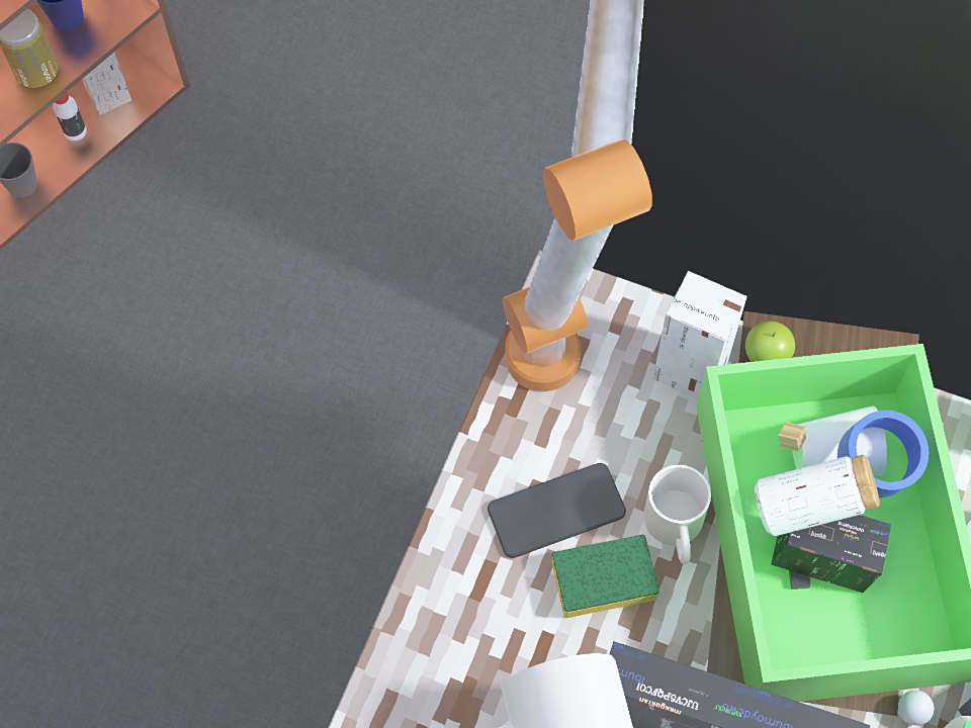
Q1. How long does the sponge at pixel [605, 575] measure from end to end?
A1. around 11 centimetres

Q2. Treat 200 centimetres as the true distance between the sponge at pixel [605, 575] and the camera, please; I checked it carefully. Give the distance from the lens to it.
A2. 200 centimetres

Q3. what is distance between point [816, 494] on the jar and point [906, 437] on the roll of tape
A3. around 17 centimetres

